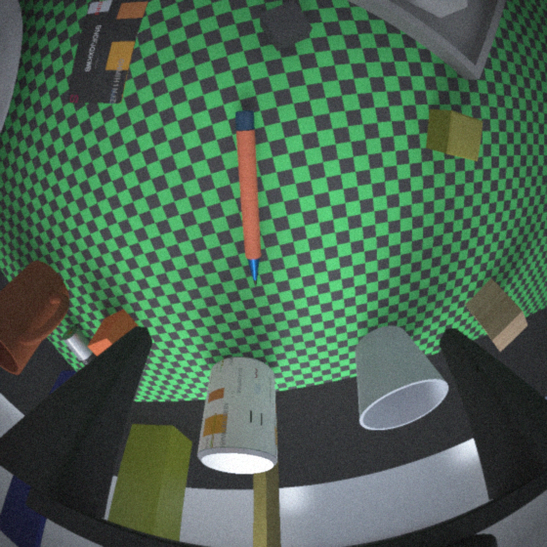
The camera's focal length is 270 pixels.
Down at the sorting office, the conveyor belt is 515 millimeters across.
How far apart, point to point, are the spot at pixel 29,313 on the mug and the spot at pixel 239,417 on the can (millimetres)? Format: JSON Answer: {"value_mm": 215}
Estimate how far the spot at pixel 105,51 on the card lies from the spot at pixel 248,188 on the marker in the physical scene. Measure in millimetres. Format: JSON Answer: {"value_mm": 155}
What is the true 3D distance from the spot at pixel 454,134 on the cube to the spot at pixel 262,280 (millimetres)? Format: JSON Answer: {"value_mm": 186}
